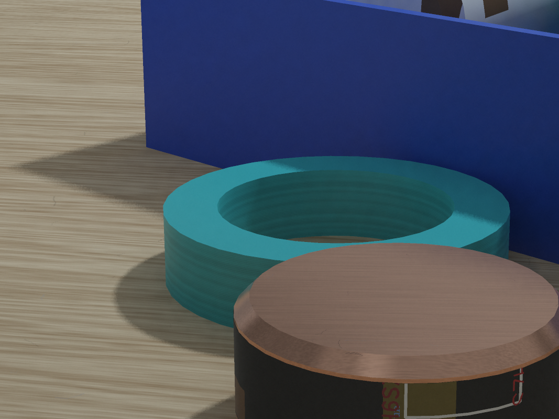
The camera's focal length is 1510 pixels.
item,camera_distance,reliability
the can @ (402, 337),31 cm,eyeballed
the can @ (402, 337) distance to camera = 35 cm
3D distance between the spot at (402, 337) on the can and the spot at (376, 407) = 2 cm
